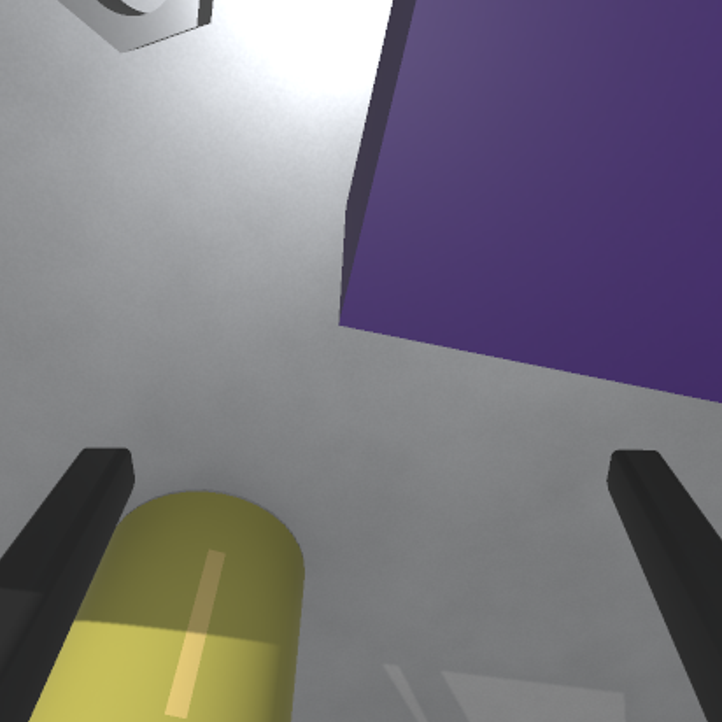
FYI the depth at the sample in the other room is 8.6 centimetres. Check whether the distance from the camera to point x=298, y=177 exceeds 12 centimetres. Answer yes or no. Yes
